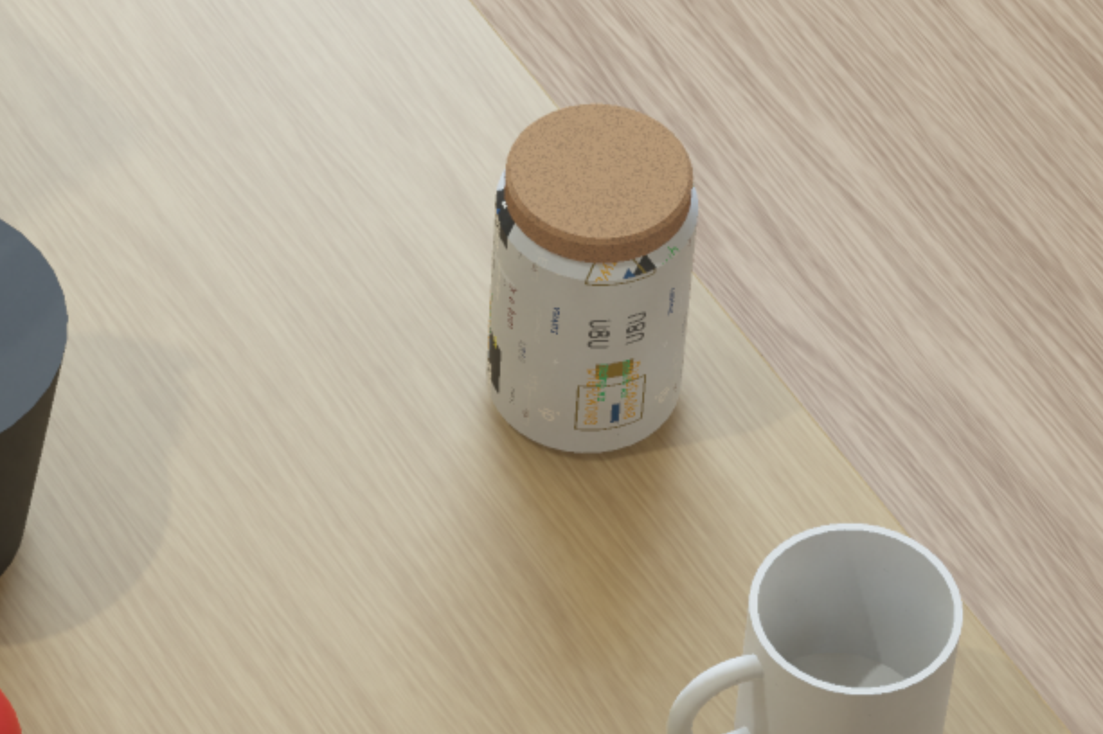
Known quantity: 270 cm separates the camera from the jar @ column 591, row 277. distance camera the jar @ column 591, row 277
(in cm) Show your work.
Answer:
Distance ≈ 270.0 cm (from the question)
There's nothing to calculate: the depth is 270.0 cm.
